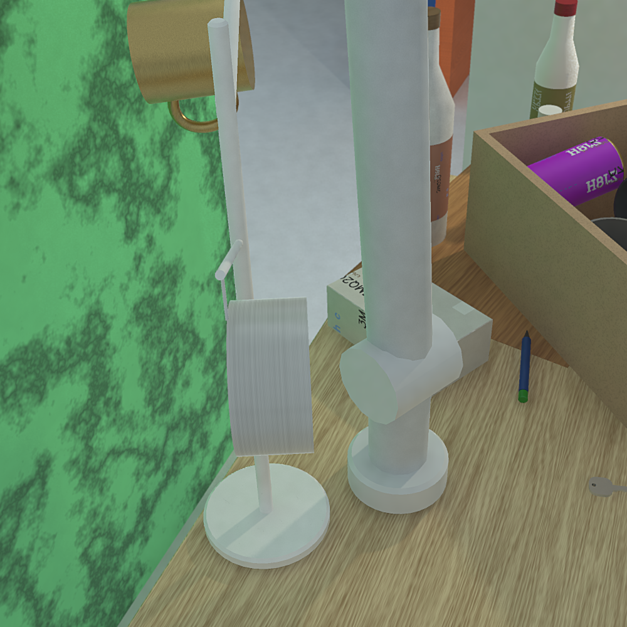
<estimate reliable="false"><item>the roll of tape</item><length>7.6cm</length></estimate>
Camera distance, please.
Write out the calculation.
True span ≈ 9.5 cm
Edges: (265, 299), (272, 454)
Span in the image = √((272 − 265)² + (454 − 299)²) = 155 px
Focal length ≈ 900 px
Depth = focal length × true span ÷ span in the image = 900 × 9.5 ÷ 155 = 55.2 cm
